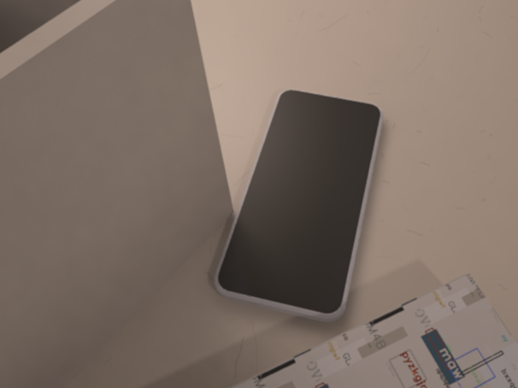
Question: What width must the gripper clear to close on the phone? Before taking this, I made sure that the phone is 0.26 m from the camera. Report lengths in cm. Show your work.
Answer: Distance from the camera ≈ 26.0 cm (from the question)
Edges: (243, 191), (363, 215)
Size in the image = √((363 - 243)² + (215 - 191)²) = 122 px
Focal length ≈ 570 px
Actual size = distance from the camera × size in the image / focal length = 26.0 × 122 / 570 = 5.6 cm
